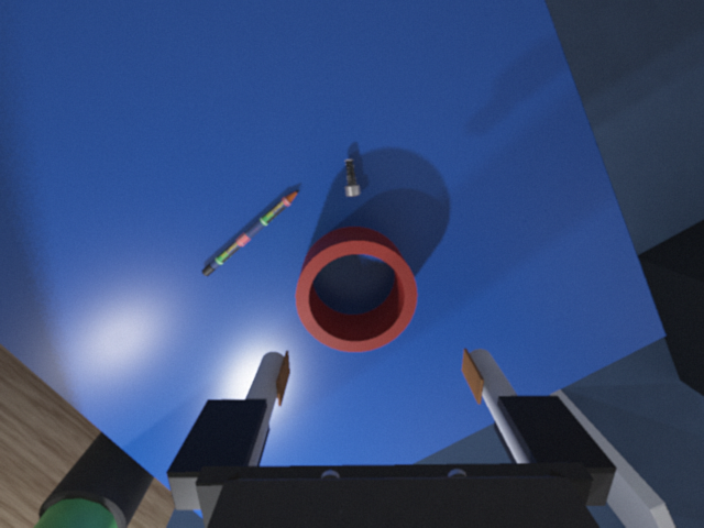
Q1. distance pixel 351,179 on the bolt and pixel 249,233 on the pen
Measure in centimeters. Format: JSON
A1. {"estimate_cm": 9.7}

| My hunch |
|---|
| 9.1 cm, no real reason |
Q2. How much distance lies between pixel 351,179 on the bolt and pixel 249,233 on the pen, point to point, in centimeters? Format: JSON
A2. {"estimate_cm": 9.7}

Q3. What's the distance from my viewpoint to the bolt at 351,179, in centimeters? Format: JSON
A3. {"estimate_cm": 28}

